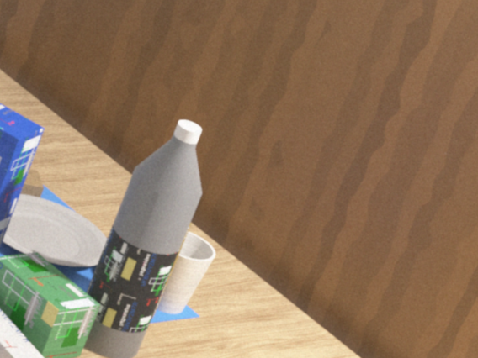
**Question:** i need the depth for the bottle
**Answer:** Approximately 3.5 m

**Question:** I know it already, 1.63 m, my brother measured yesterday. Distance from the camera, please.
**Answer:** 1.63 m

